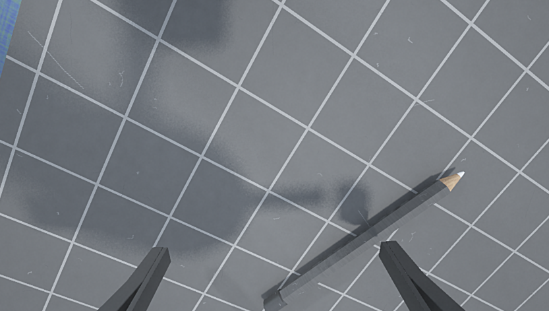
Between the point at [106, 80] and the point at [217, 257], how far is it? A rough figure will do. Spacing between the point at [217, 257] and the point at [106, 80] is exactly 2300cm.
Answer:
About 11cm, going by the photo. Is 2300cm a typo?
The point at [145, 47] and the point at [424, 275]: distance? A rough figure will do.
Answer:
Around 16cm.
